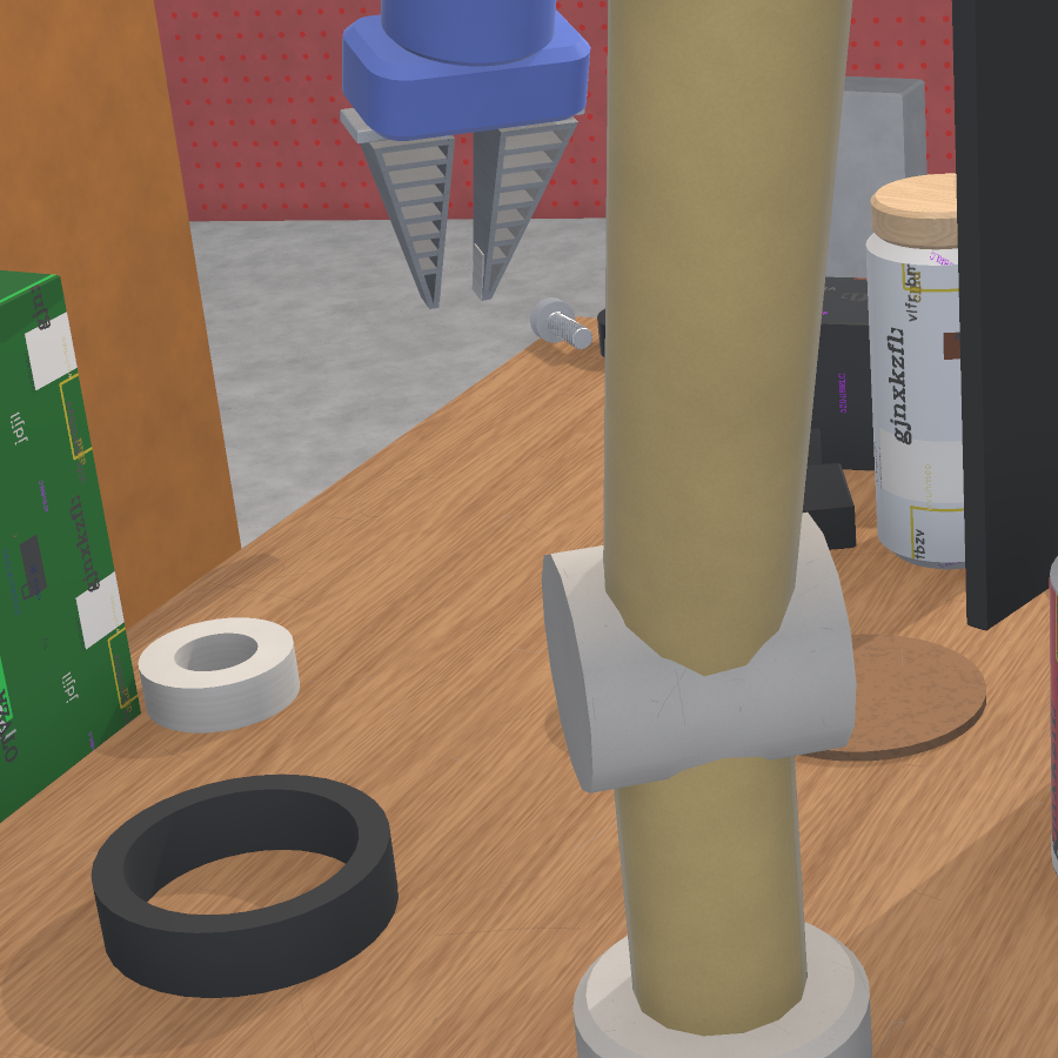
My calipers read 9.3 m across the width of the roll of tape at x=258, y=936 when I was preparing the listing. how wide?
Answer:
About 9.3cm, going by the photo. Is 9.3 m a typo?
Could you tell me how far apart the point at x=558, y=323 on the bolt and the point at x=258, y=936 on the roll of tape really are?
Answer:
57.5cm
